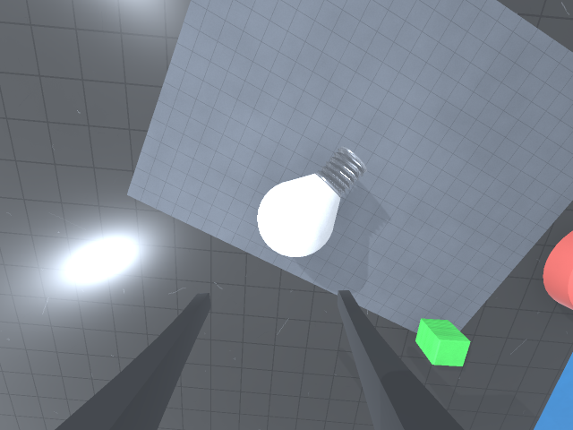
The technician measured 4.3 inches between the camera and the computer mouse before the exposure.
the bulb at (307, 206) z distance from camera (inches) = 4.9
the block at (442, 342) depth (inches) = 6.9
